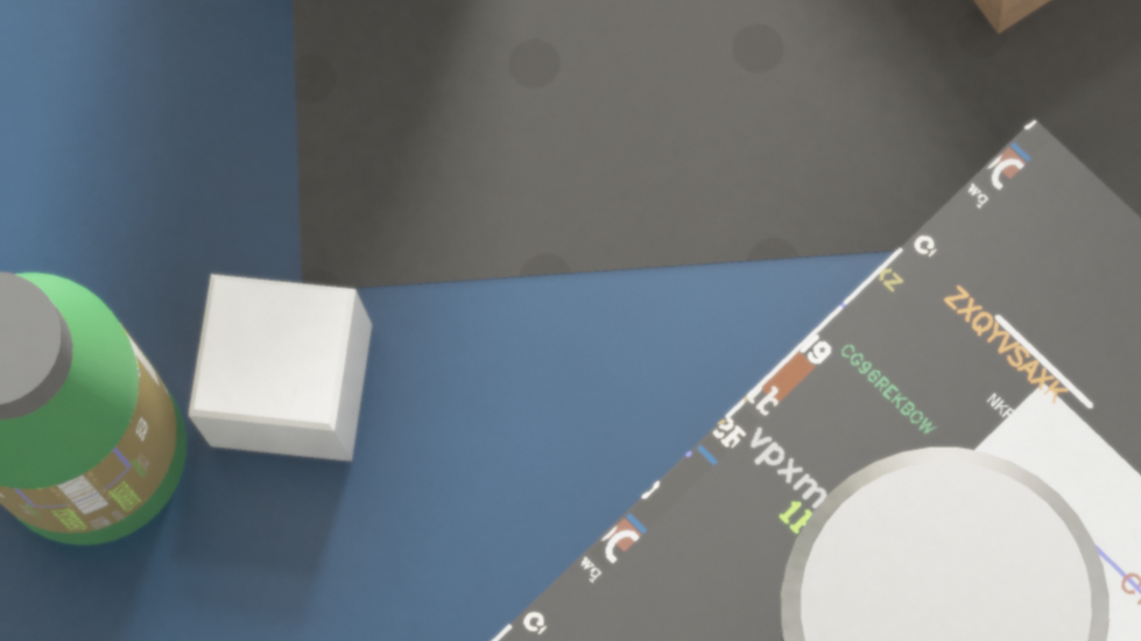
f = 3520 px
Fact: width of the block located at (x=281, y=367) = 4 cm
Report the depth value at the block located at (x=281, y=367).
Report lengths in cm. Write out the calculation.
Physical span ≈ 4.0 cm (from the question)
Edge pixels: (198, 358), (363, 376)
Span in the image = √((363 - 198)² + (376 - 358)²) = 166 px
Distance from the camera = focal length · physical span / span in the image = 3520 · 4.0 / 166 = 84.8 cm
